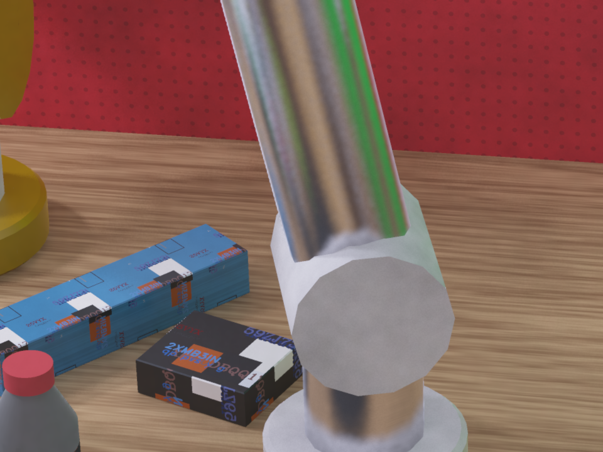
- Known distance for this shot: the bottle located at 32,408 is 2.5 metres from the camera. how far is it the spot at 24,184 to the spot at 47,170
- 0.11 metres
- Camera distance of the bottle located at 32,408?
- 2.5 metres
